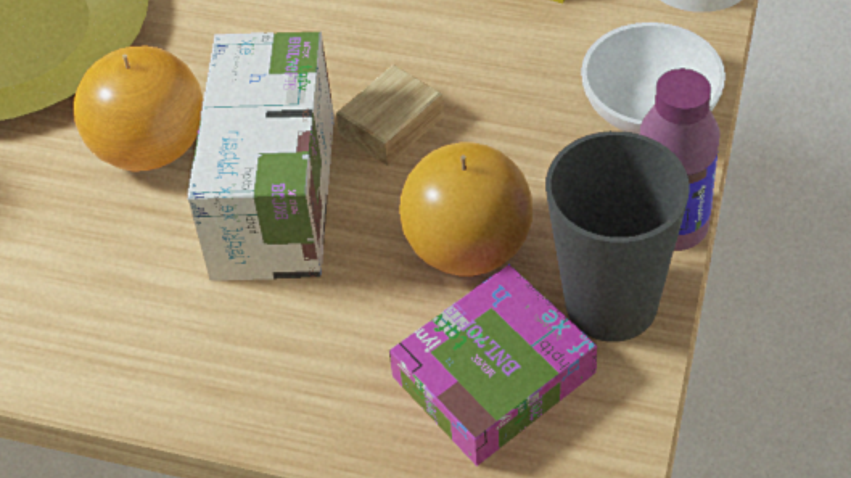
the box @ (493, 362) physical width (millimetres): 88
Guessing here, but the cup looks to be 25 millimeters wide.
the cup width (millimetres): 66
